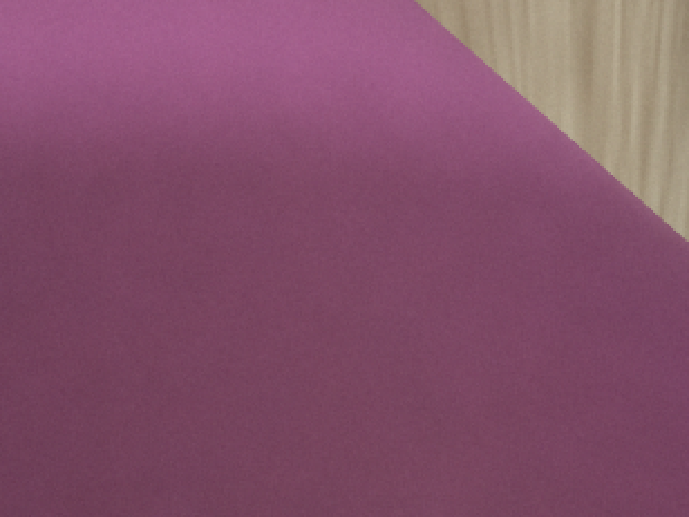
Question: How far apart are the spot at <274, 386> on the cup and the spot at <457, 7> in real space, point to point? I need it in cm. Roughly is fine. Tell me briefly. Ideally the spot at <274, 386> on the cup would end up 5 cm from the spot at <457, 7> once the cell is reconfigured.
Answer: approx 8 cm

